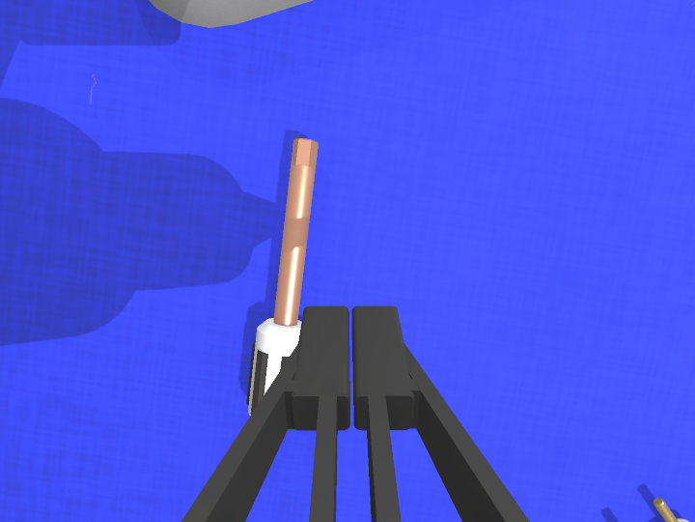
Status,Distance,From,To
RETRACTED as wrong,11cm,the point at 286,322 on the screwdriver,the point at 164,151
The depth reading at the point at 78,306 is 18cm.
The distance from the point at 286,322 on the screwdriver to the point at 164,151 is 9cm.
